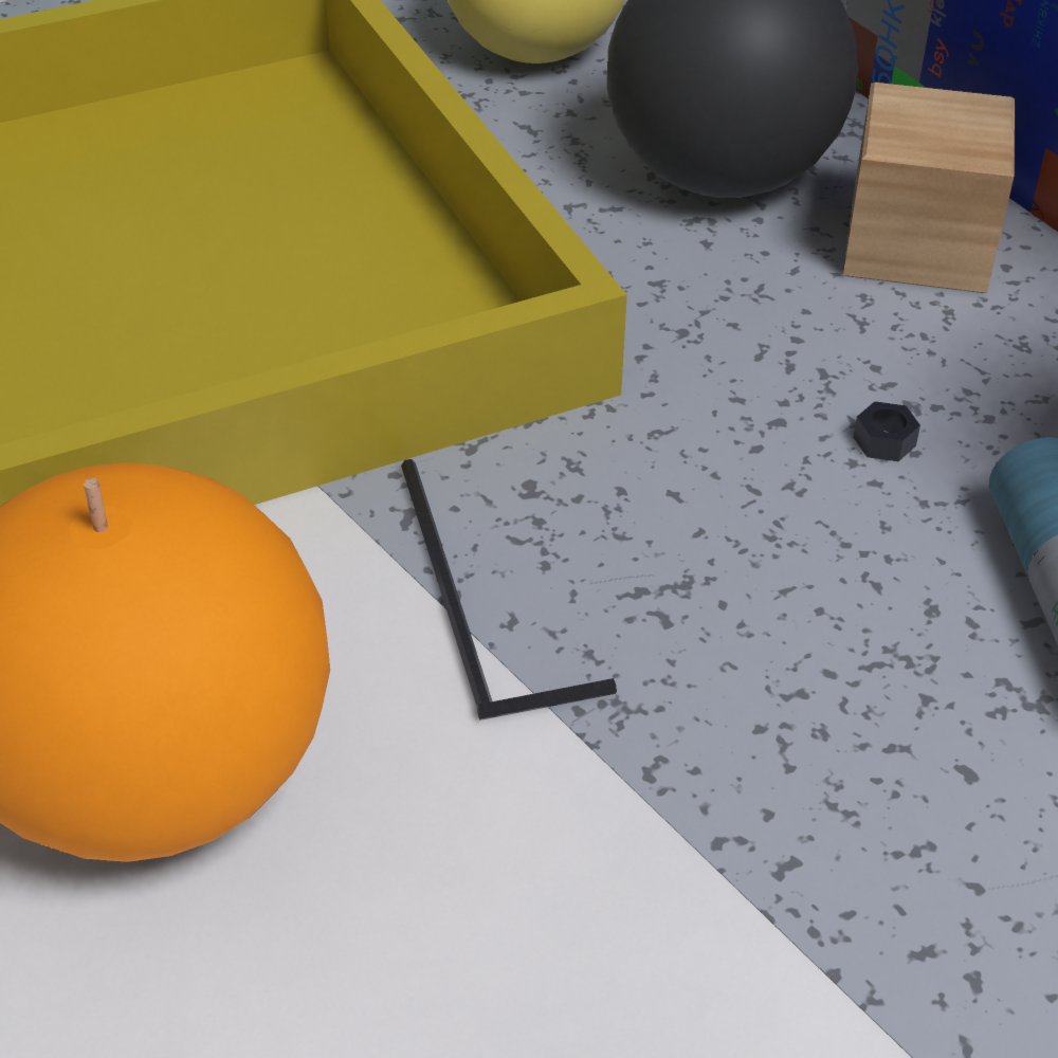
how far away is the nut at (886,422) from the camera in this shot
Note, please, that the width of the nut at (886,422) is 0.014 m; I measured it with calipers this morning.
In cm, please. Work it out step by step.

True size ≈ 1.4 cm (given)
Endpoints: (855, 427), (917, 435)
Apparent size = √((917 - 855)² + (435 - 427)²) = 63 px
Focal length ≈ 1820 px
Distance from the camera = focal length × true size / apparent size = 1820 × 1.4 / 63 = 40.4 cm
